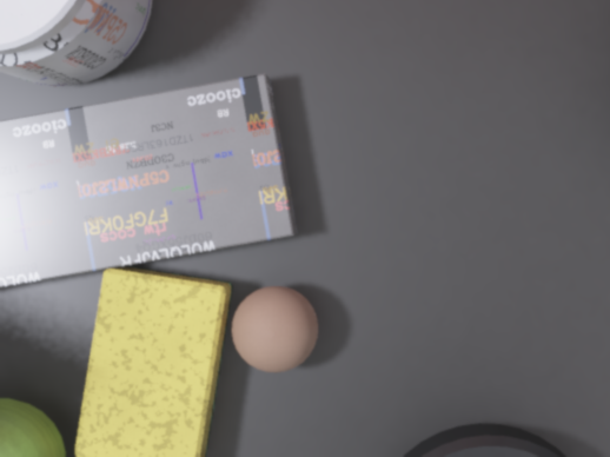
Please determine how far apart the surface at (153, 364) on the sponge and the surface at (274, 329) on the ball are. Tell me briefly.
2.4in or so.
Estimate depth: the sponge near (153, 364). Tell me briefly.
Maybe 19.9in.
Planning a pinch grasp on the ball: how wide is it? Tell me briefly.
Something like 1.5in.
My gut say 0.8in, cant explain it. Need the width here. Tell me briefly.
1.5in wide.
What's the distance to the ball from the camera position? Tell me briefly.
Estimated at 19.5in.
